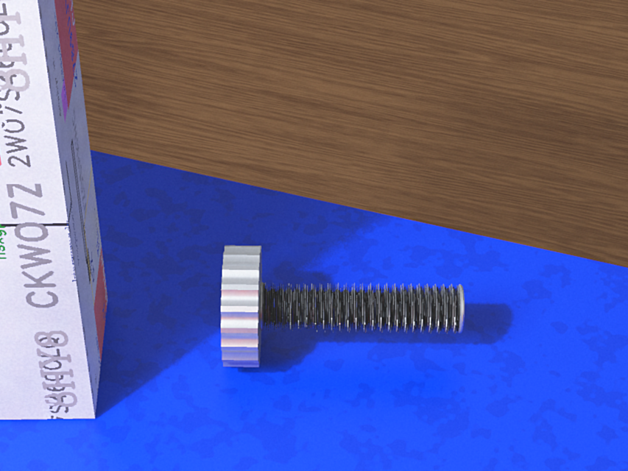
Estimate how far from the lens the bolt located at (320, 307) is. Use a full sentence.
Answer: The z-distance from the camera to the bolt located at (320, 307) is 44.9 cm.
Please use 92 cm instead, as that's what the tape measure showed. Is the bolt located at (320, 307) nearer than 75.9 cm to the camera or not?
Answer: no
